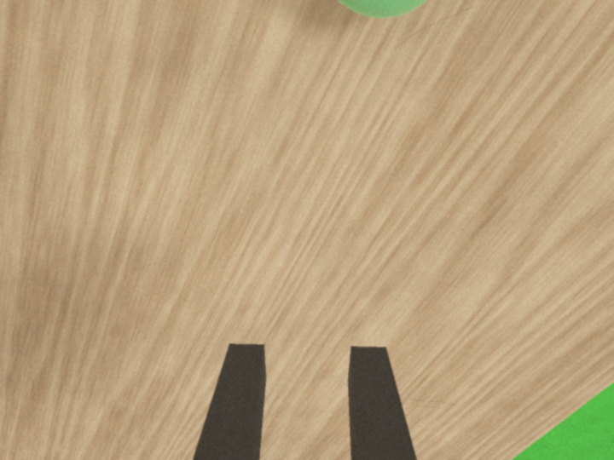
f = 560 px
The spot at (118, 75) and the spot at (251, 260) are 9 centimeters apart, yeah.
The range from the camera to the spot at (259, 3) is 17 centimeters.
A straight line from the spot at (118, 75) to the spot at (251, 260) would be 9 centimeters long.
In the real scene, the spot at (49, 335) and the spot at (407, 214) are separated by 18 centimeters, point to point.
